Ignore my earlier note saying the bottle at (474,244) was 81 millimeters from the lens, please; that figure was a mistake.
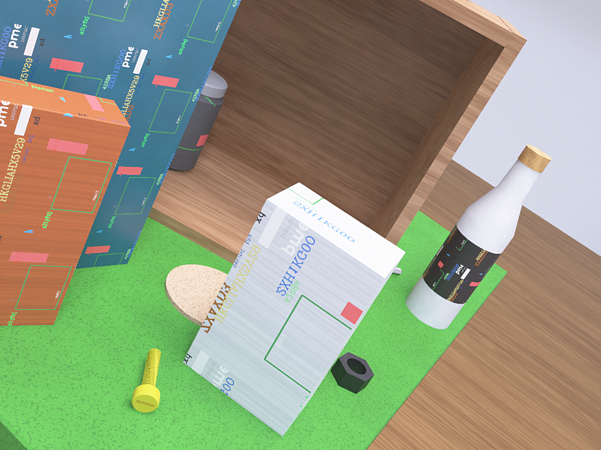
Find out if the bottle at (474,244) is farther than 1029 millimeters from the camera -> no
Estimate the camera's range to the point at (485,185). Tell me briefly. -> The point at (485,185) is at a depth of 4921 millimeters.
